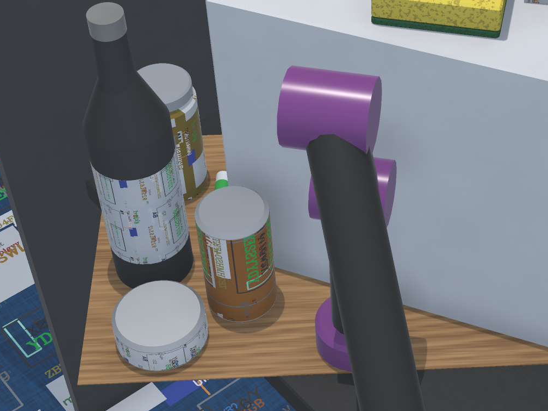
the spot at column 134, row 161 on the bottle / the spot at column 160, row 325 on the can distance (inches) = 6.1
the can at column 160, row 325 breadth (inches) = 3.3
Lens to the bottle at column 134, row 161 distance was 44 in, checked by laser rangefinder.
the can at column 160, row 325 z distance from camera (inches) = 46.1
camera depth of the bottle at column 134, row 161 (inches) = 44
